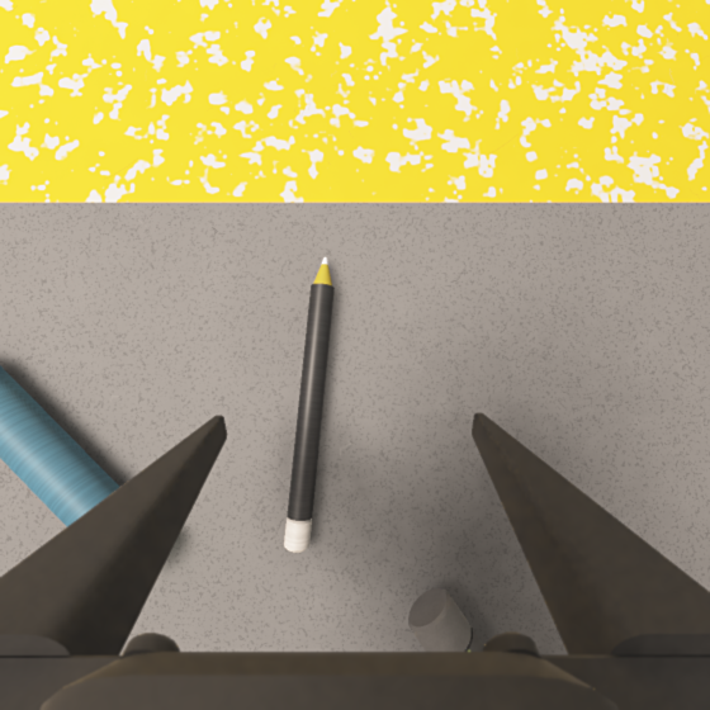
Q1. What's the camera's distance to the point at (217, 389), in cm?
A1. 13.7 centimetres

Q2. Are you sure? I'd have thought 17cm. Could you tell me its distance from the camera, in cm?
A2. 13.7 centimetres

